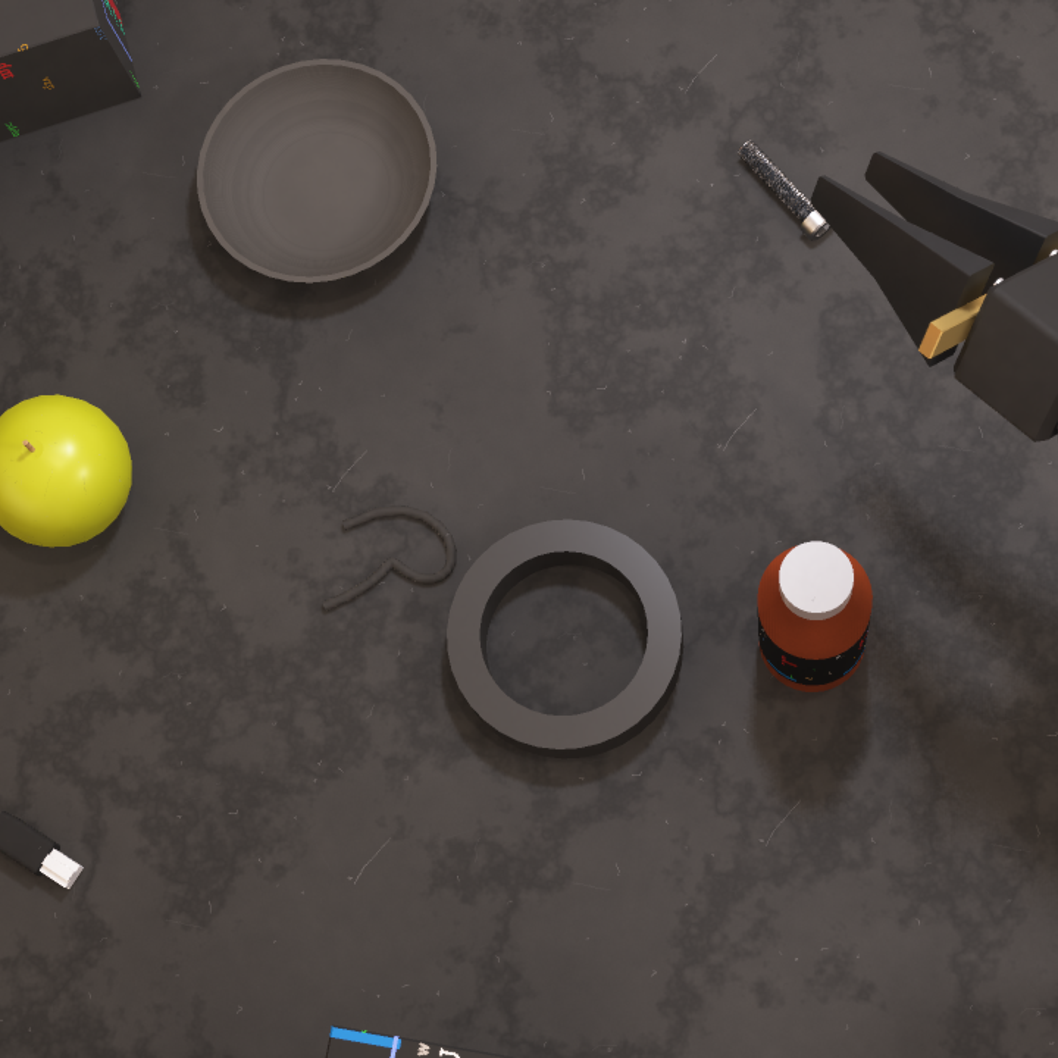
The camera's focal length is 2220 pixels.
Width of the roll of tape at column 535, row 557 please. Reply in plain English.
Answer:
The span of the roll of tape at column 535, row 557 from edge to edge is 10.6 cm.
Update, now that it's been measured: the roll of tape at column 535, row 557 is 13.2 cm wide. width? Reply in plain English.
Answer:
For the roll of tape at column 535, row 557, the width is 13.2 cm.
